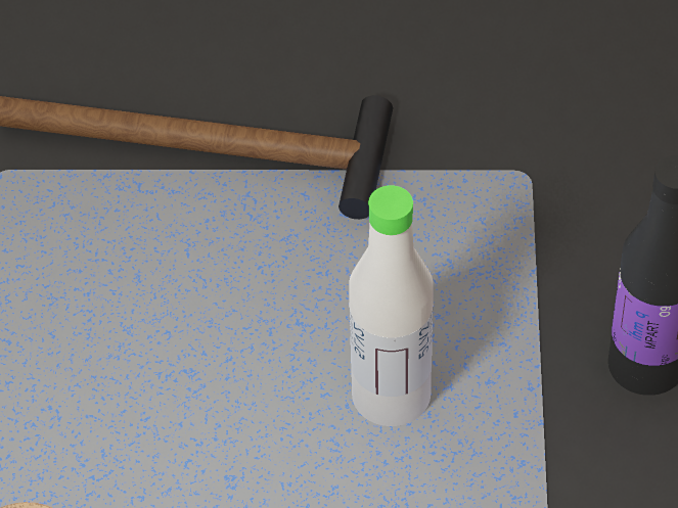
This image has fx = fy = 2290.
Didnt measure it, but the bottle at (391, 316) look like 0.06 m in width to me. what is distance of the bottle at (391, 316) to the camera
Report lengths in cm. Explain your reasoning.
Actual span ≈ 5.8 cm
Opposite edges: (350, 305), (432, 305)
Span in pixels = 432 - 350 = 82 px
Distance from the camera = focal length * actual span / span in pixels = 2290 * 5.8 / 82 = 162.0 cm
